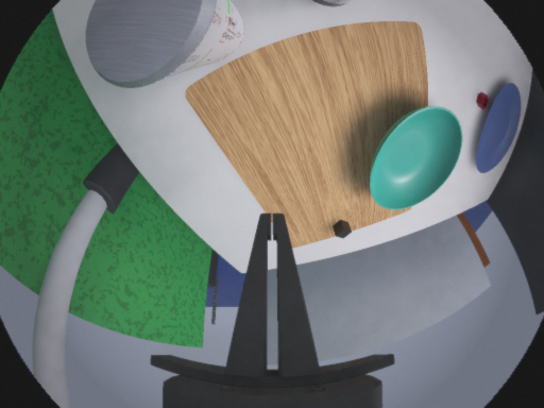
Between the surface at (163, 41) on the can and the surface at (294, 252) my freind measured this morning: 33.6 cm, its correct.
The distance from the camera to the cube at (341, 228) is 25.2 cm.
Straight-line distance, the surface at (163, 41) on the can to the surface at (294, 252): 33.6 cm.
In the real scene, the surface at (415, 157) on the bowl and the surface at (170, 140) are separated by 28.3 cm, point to point.
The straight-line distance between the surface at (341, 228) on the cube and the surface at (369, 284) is 32.4 cm.
